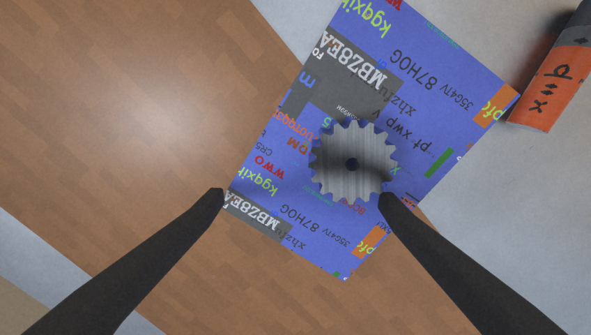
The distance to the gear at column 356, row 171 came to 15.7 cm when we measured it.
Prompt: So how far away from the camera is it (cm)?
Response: 15.7 centimeters.

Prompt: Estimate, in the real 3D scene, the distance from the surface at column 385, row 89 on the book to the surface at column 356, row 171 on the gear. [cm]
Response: 6.3 centimeters.

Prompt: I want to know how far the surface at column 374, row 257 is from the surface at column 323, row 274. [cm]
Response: 5.3 centimeters.

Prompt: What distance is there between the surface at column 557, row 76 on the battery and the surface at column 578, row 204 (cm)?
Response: 12.1 centimeters.

